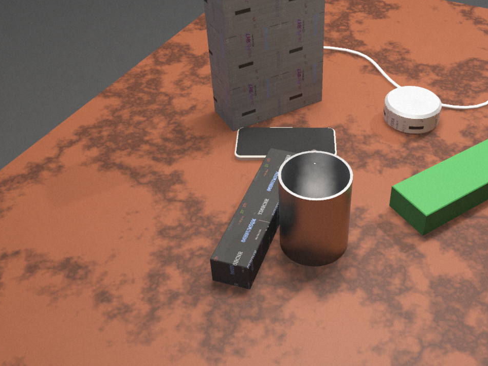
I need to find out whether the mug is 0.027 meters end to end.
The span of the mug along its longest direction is 0.133 meters.
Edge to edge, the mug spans 0.079 meters.
